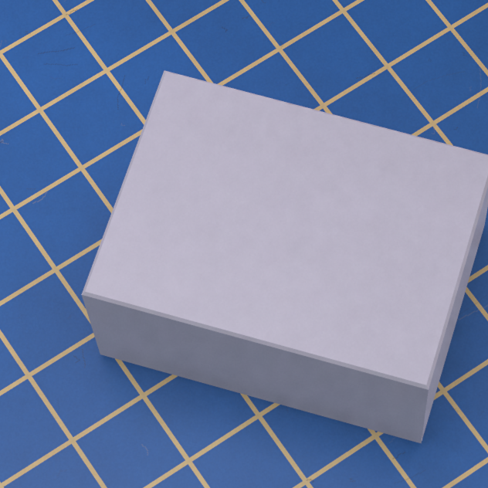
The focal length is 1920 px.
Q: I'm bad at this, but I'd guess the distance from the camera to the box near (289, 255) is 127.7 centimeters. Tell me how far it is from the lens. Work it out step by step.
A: Actual size ≈ 9.6 cm
Endpoints: (114, 204), (462, 301)
Apparent size = √((462 - 114)² + (301 - 204)²) = 361 px
Depth = focal length · actual size / apparent size = 1920 · 9.6 / 361 = 51.1 cm
